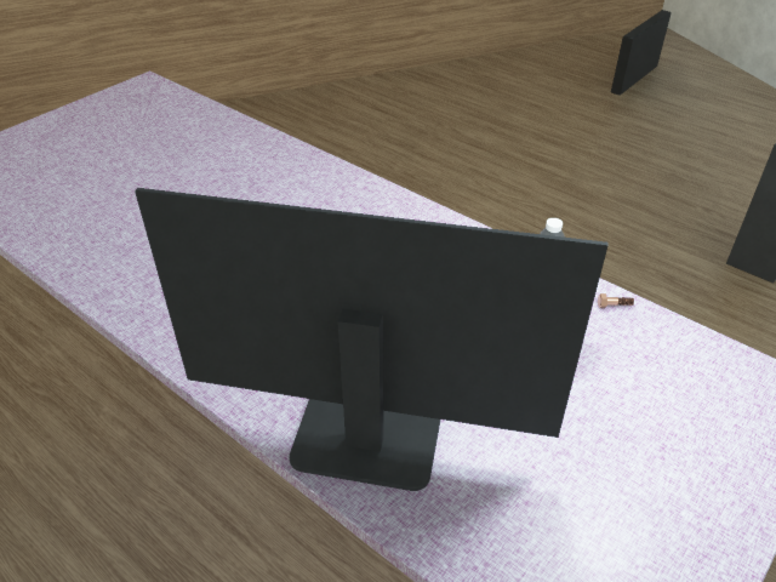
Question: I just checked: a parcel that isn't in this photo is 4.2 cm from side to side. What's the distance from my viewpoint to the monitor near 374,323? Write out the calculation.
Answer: Physical span ≈ 57.3 cm
Edges: (173, 327), (574, 374)
Span in the image = sqrt((574 - 173)^2 + (374 - 327)^2) = 404 px
Focal length ≈ 720 px
Depth = focal length * physical span / span in the image = 720 * 57.3 / 404 = 102.1 cm
